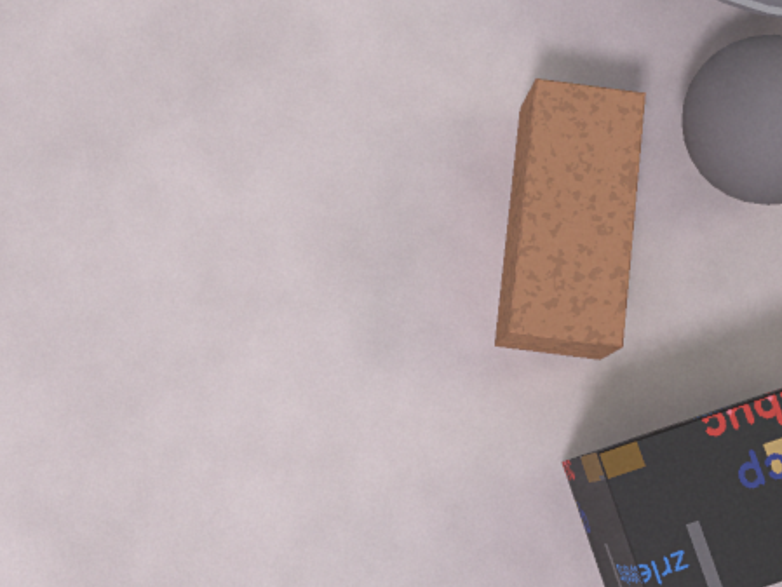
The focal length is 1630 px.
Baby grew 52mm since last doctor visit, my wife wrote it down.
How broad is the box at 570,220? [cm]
The span of the box at 570,220 from edge to edge is 4.8 cm.
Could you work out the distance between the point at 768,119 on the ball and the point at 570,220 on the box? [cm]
Measured point to point, the point at 768,119 on the ball and the point at 570,220 on the box are 8.3 cm apart.
